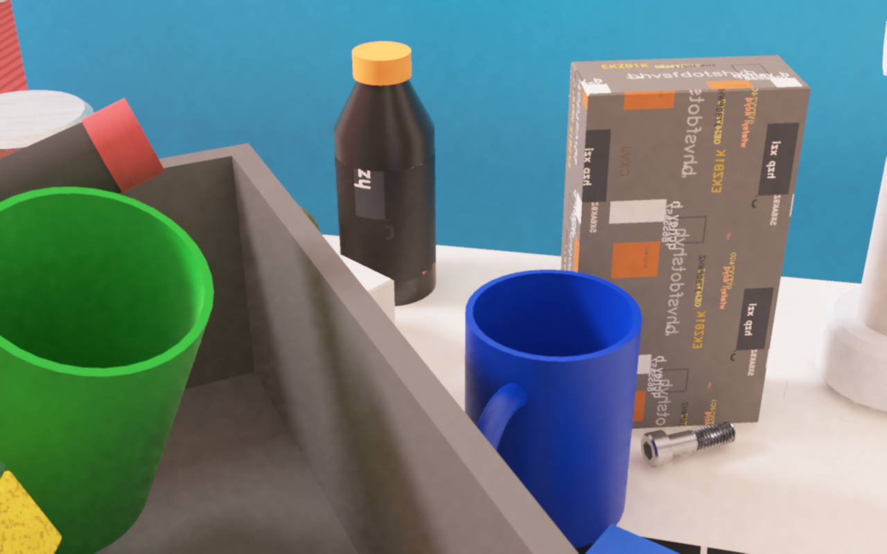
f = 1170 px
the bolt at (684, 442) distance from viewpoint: 51.7 cm
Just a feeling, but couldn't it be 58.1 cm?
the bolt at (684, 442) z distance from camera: 51.7 cm
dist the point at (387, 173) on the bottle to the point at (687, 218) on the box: 17.4 cm
